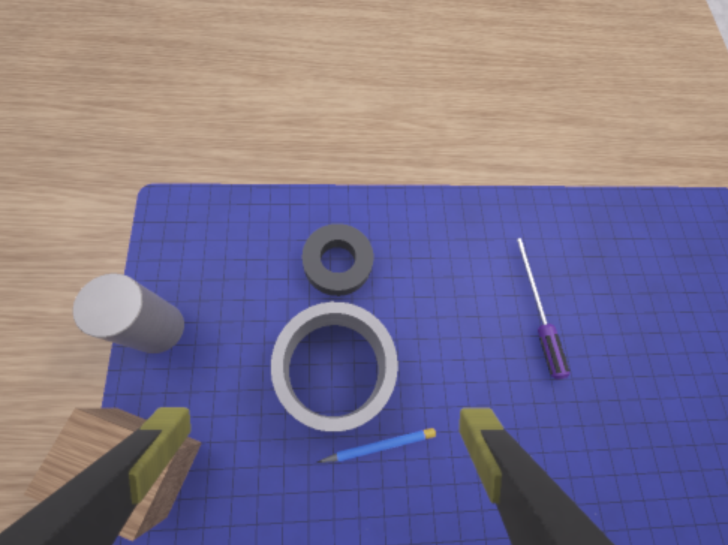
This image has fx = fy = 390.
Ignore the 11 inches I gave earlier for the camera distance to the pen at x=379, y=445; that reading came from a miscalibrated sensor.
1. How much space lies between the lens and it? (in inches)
12.1 inches.
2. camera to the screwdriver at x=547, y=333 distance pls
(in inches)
13.5 inches.
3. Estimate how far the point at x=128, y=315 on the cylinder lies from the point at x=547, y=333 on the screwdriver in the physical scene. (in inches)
13 inches.
